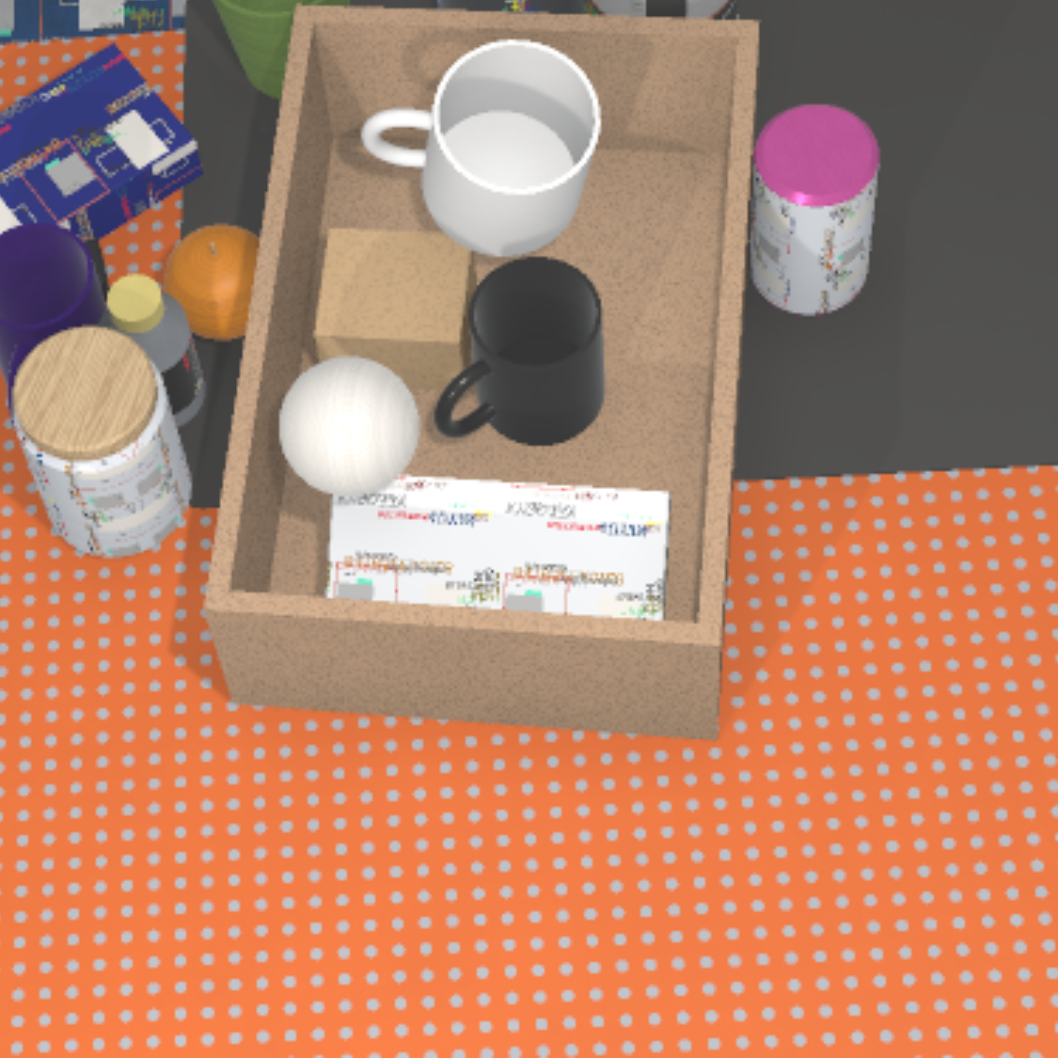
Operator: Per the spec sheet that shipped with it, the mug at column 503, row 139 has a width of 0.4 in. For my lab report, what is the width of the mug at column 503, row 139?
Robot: It looks closer to 0.4 ft, so I'd double-check that 0.4 in.
